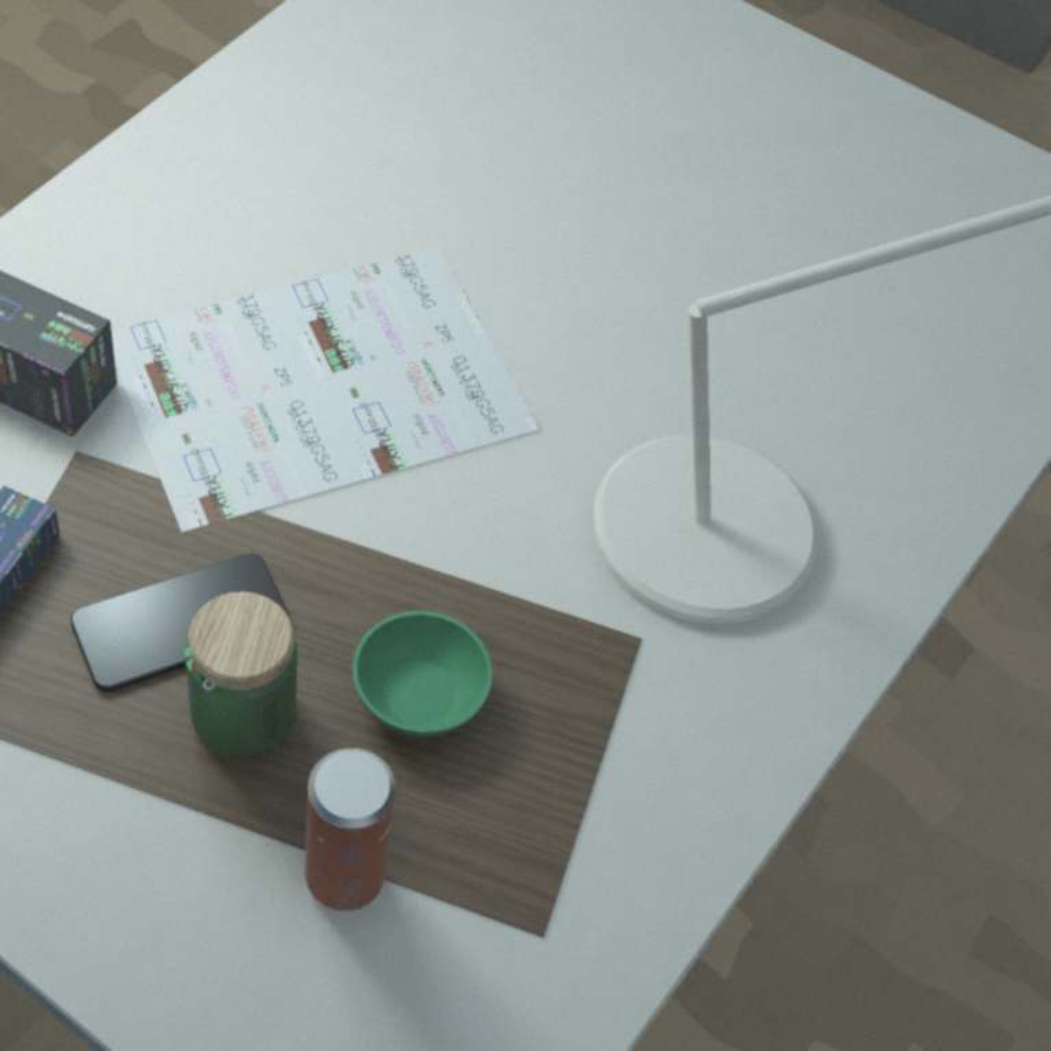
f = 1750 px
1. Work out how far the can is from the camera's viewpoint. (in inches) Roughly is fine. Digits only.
41
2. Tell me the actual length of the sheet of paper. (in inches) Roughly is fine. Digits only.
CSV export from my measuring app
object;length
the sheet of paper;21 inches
21
